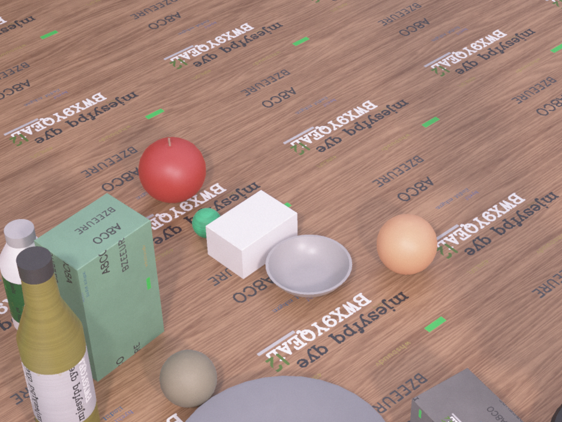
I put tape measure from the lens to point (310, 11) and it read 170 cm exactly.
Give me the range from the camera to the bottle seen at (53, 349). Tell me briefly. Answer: 104.8 cm.
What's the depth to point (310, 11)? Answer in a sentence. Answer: The stated value is 170 cm.
